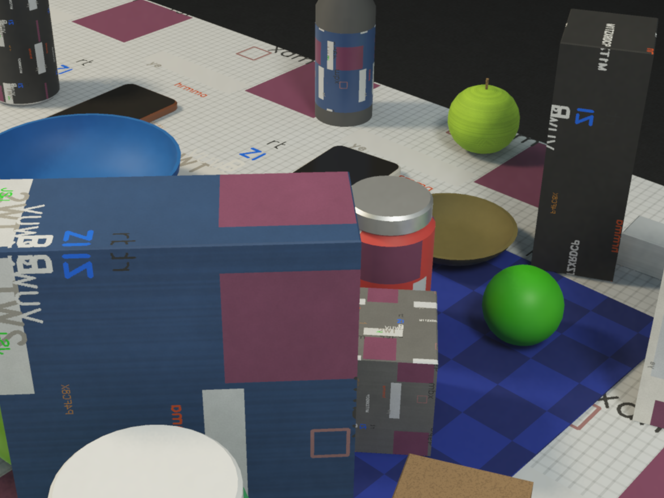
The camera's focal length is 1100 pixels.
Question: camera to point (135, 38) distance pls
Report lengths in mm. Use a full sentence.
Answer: In camera coordinates, point (135, 38) has a depth of 1256 mm.

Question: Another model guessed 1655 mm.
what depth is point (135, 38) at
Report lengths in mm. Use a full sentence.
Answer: Point (135, 38) has a depth from the camera of 1256 mm.

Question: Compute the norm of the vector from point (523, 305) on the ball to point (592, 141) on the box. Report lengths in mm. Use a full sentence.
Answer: From point (523, 305) on the ball to point (592, 141) on the box it is 138 mm.

